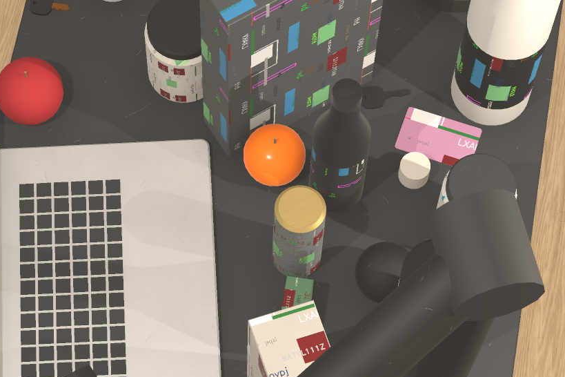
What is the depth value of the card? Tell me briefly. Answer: Maybe 2.08 m.
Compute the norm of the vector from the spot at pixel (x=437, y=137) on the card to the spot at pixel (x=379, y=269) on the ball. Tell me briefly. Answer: Around 0.21 m.
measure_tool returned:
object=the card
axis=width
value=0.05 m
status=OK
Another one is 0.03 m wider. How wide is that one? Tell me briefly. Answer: That comes to 0.08 m.
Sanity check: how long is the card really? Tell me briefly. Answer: It's 0.08 m long.
